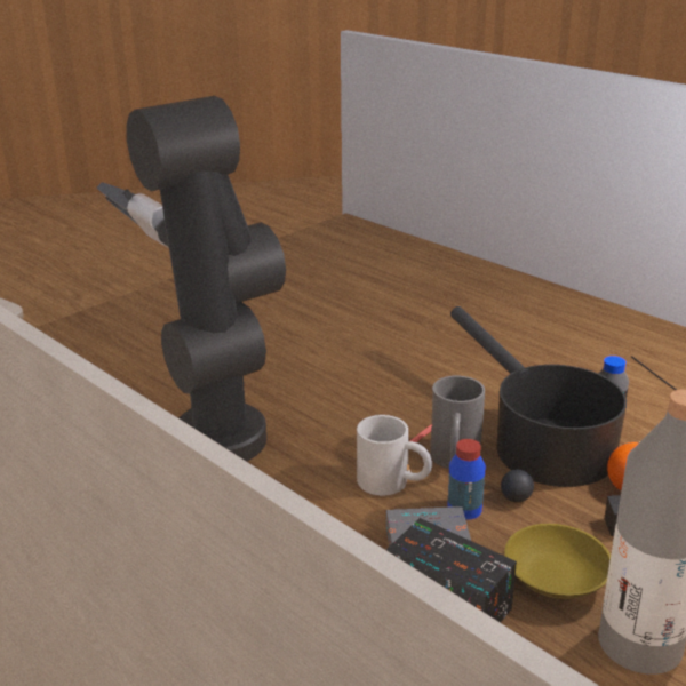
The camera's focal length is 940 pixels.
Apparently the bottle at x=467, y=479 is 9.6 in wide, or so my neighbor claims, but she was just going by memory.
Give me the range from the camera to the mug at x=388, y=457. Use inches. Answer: around 48.4 in
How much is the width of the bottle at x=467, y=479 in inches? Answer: around 1.7 in
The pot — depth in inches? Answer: around 54.8 in
